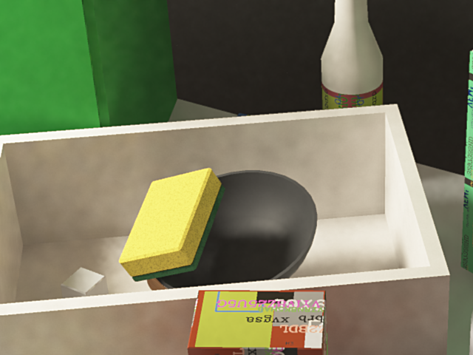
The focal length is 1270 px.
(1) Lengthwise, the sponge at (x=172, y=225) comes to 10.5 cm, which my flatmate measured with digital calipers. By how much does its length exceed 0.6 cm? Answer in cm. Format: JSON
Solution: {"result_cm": 9.9}
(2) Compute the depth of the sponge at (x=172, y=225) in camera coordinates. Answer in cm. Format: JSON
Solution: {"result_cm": 107.4}
